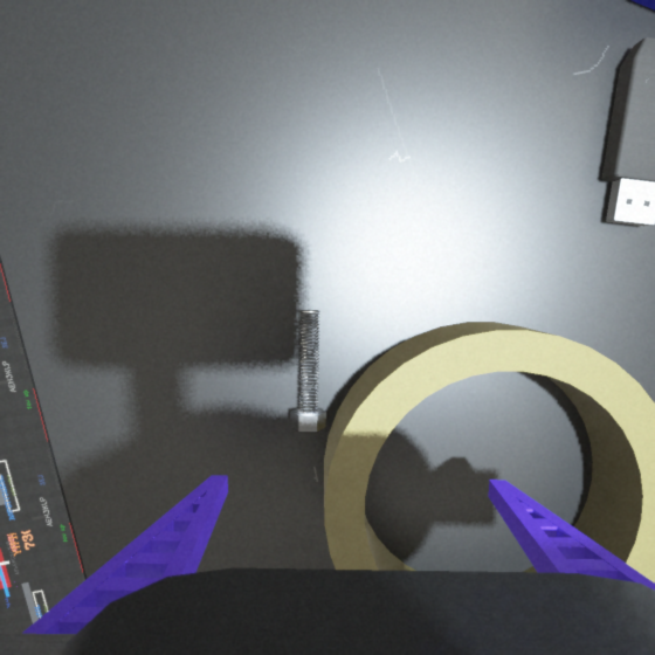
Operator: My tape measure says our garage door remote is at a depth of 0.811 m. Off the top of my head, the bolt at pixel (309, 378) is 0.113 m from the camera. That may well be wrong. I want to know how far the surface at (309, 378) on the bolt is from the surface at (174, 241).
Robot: about 0.058 m
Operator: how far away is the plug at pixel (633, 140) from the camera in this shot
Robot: about 0.136 m
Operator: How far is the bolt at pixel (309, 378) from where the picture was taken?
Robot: about 0.142 m
